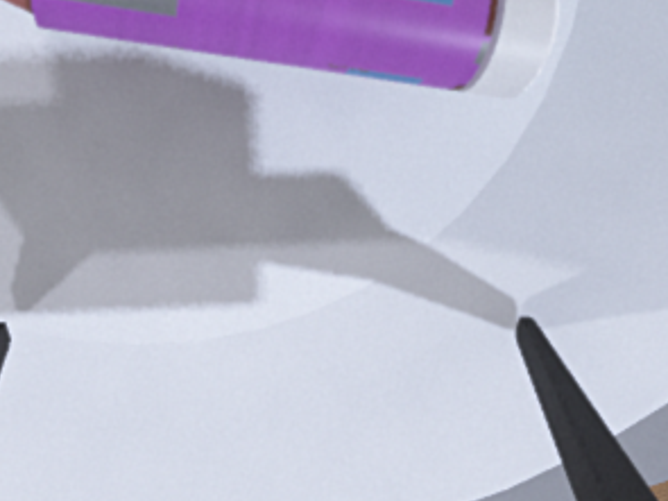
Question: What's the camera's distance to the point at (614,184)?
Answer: 12 centimetres

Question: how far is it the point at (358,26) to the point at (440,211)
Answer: 5 centimetres

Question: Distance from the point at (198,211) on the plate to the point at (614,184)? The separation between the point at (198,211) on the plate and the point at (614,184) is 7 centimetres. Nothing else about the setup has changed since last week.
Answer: 7 centimetres

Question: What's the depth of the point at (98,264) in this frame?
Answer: 13 centimetres

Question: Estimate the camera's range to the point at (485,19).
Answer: 9 centimetres

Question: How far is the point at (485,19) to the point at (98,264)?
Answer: 8 centimetres

